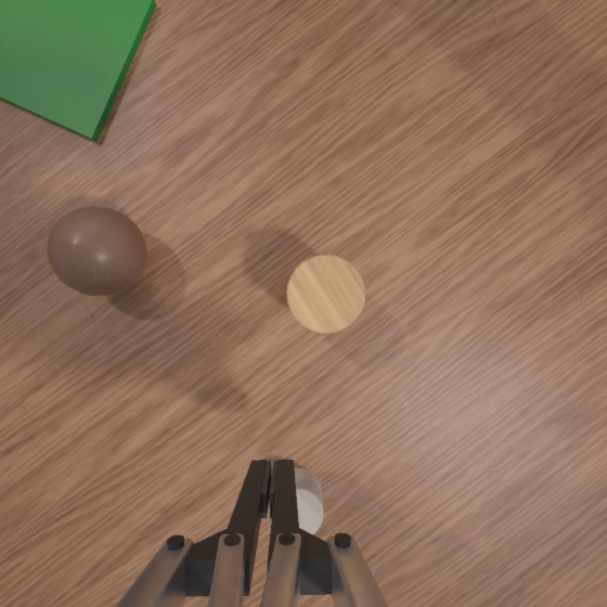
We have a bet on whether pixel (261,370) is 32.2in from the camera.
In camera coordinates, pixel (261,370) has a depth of 8.5in.
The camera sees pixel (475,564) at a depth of 8.6in.
